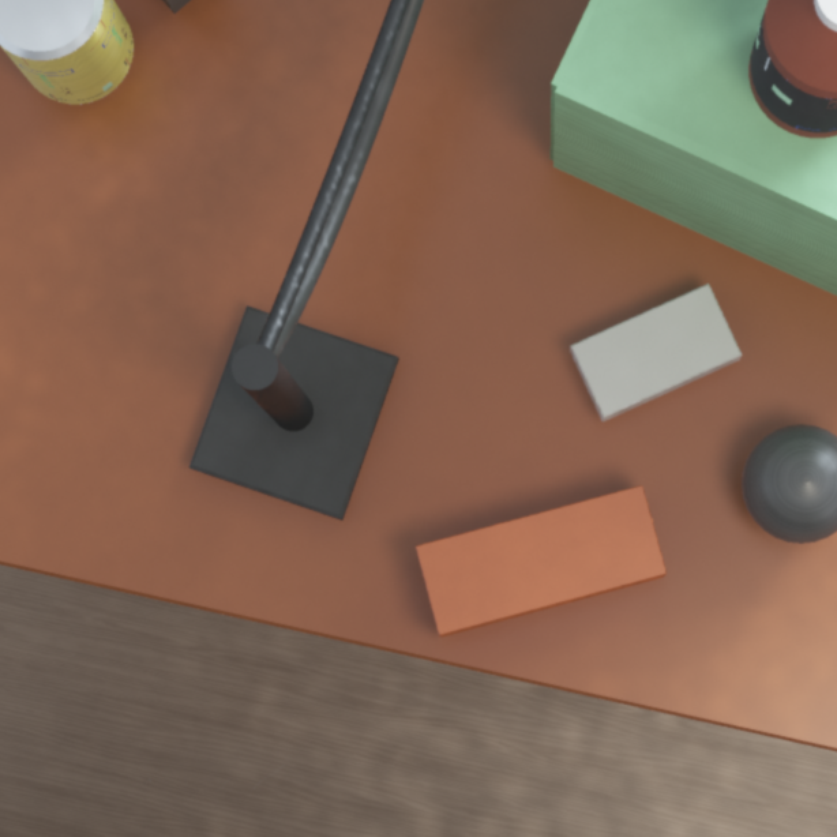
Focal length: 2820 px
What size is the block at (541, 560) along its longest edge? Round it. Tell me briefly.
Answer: About 13 centimeters, I think.
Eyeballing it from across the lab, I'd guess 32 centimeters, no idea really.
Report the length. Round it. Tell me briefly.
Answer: Estimated 13 centimeters.
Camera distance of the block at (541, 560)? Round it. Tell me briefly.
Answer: Roughly 156 centimeters.
